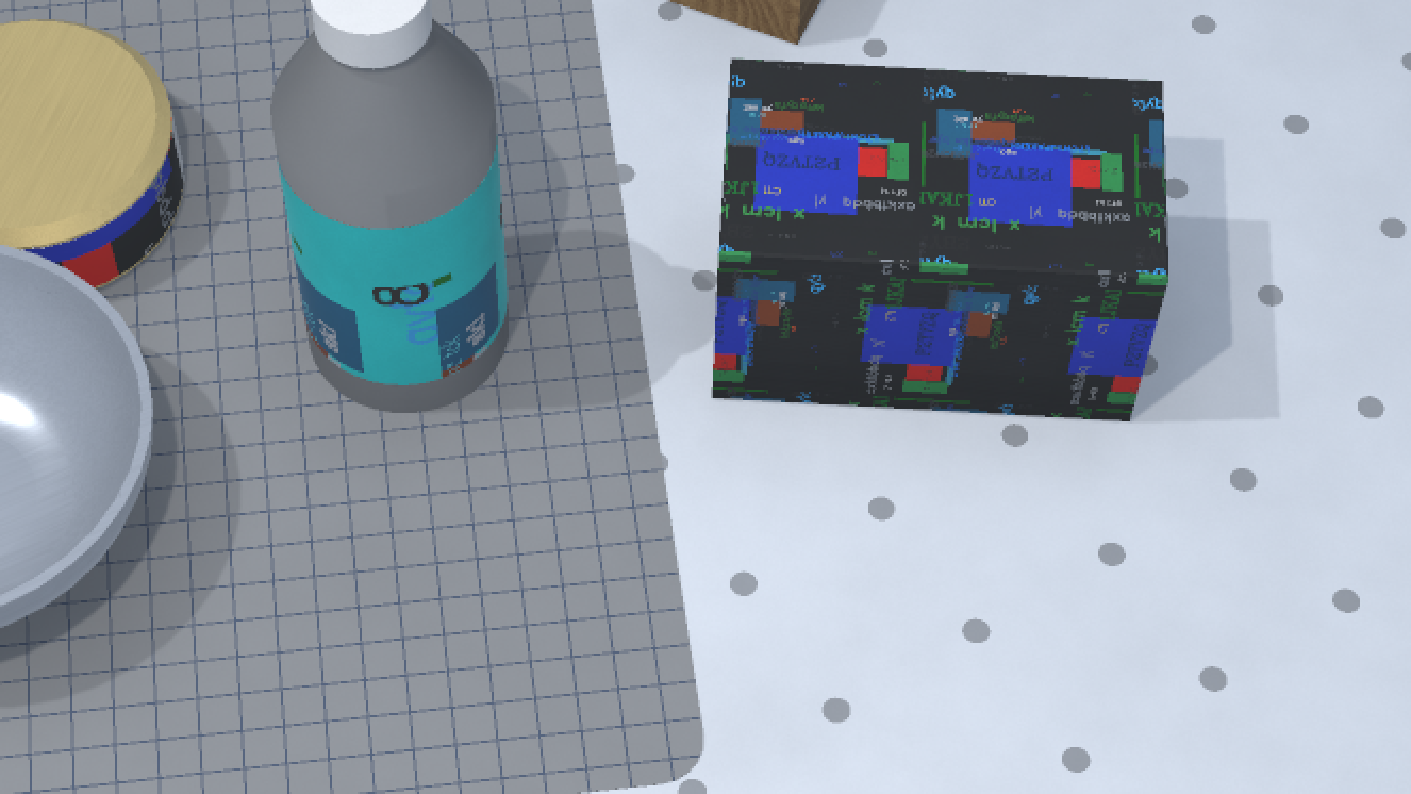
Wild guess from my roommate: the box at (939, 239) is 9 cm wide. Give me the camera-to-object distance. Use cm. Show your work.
Actual size ≈ 12.1 cm
Opposite edges: (719, 228), (1168, 252)
Size in the image = √((1168 - 719)² + (252 - 228)²) = 450 px
Focal length ≈ 2900 px
Distance = focal length · actual size / size in the image = 2900 · 12.1 / 450 = 78.0 cm
